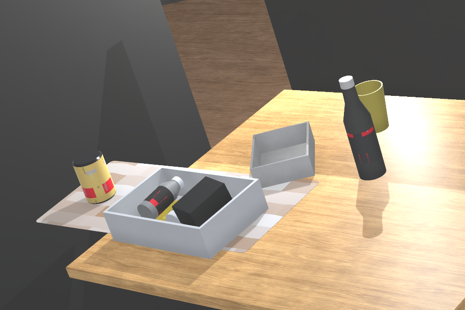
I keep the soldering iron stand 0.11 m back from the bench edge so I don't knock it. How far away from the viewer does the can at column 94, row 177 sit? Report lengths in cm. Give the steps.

Real size ≈ 7.3 cm
Edges: (79, 182), (108, 171)
Apparent size = √((108 - 79)² + (182 - 171)²) = 31 px
Focal length ≈ 1340 px
Distance = focal length × real size / apparent size = 1340 × 7.3 / 31 = 315.5 cm
